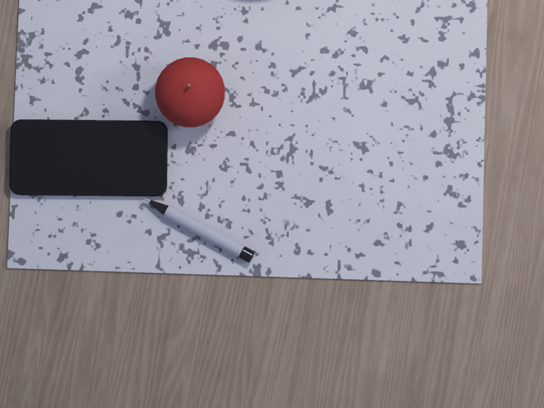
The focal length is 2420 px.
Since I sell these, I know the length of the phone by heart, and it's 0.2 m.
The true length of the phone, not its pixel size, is 0.2 m.
